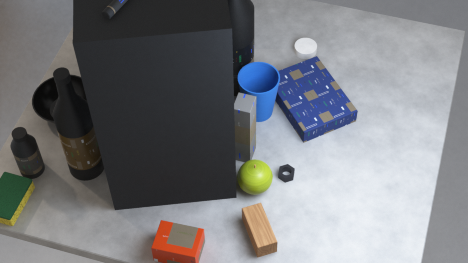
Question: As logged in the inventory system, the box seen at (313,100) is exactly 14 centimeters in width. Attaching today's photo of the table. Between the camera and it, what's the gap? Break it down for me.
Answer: Physical span ≈ 14.0 cm, as given
Edge pixels: (286, 116), (336, 82)
Span in pixels = √((336 − 286)² + (116 − 82)²) = 60 px
Focal length ≈ 820 px
Distance from the camera = focal length × physical span / span in pixels = 820 × 14.0 / 60 = 191.3 cm
